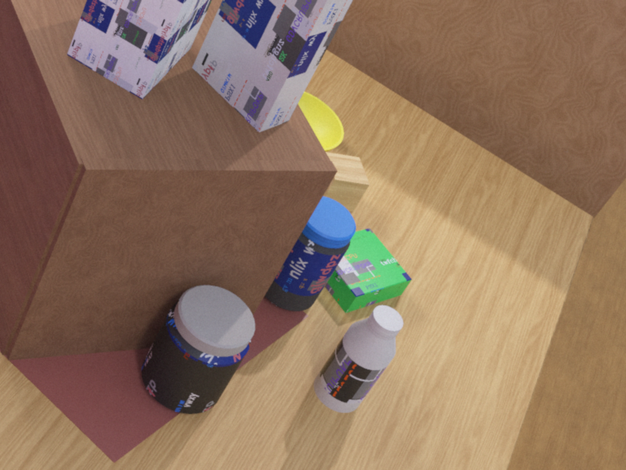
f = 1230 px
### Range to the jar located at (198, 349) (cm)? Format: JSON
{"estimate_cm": 102.4}

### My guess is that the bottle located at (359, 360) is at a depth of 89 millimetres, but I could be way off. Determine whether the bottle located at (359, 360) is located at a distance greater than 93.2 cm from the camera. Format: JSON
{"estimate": true}

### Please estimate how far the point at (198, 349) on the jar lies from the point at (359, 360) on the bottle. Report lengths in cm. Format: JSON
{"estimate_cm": 16.6}

